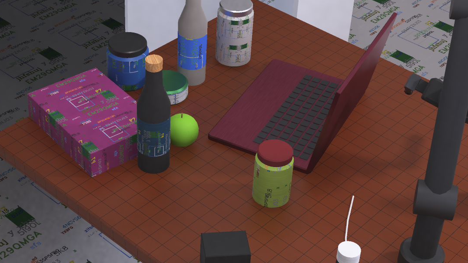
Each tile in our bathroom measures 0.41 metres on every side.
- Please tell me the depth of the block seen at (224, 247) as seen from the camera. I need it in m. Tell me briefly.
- 1.42 metres.
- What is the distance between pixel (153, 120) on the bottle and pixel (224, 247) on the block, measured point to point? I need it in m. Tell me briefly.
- I get 0.28 metres.
